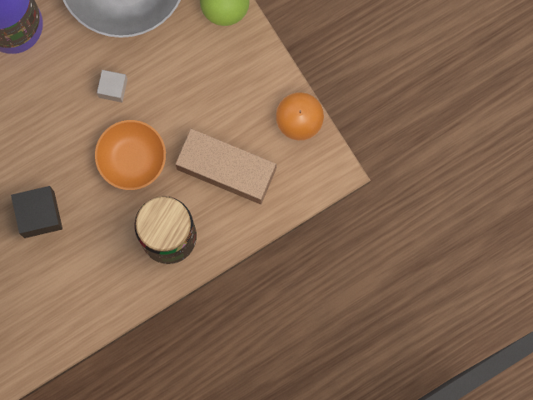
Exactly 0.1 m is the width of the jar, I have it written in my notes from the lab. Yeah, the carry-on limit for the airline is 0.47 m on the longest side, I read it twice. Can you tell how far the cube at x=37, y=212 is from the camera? about 3.44 m
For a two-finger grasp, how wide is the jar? 0.1 m
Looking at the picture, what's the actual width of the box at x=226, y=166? about 0.08 m
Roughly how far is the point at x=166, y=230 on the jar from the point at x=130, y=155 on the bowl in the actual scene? about 0.25 m
